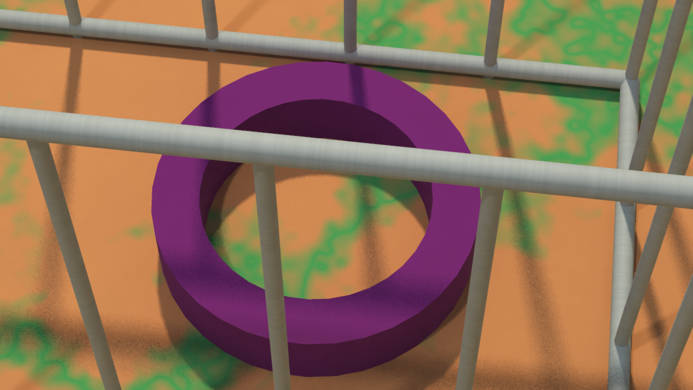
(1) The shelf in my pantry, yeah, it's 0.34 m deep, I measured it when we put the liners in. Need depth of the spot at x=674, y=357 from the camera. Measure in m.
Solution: About 0.4 m.
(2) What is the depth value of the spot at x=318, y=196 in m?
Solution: About 0.55 m.
